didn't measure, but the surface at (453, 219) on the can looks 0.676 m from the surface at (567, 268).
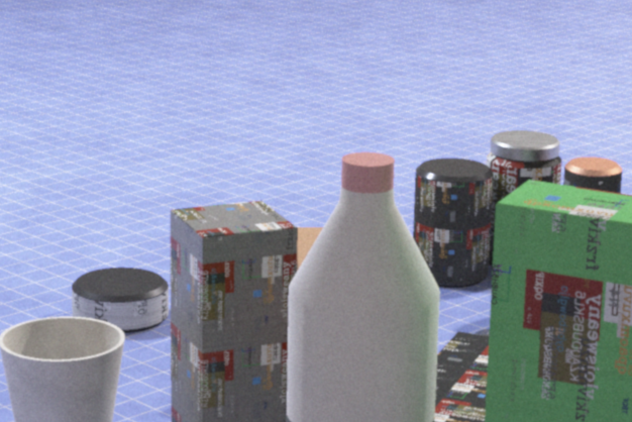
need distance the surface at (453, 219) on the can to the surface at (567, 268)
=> 0.752 m
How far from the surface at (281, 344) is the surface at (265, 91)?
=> 1.221 m
